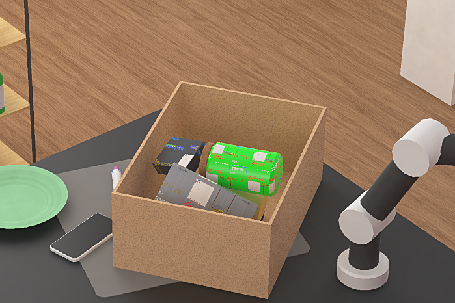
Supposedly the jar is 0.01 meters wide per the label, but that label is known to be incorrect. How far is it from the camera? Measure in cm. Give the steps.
Physical size ≈ 8.1 cm
Edge pixels: (236, 190), (244, 147)
Size in the image = sqrt((244 - 236)^2 + (190 - 147)^2) = 44 px
Focal length ≈ 1750 px
Depth = focal length * physical size / size in the image = 1750 * 8.1 / 44 = 322.2 cm
